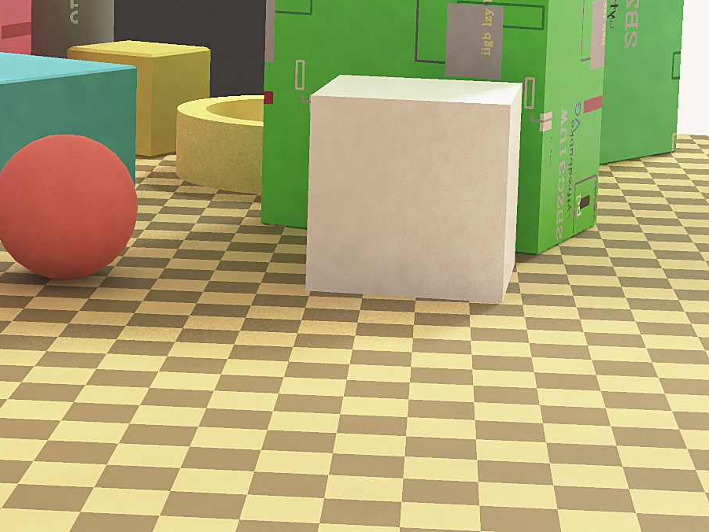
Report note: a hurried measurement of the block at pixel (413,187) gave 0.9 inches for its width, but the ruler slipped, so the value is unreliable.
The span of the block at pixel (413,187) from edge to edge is 2.4 inches.
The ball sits 21.2 inches from the camera.
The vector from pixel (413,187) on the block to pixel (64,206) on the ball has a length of 3.7 inches.
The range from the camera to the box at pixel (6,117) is 24.4 inches.
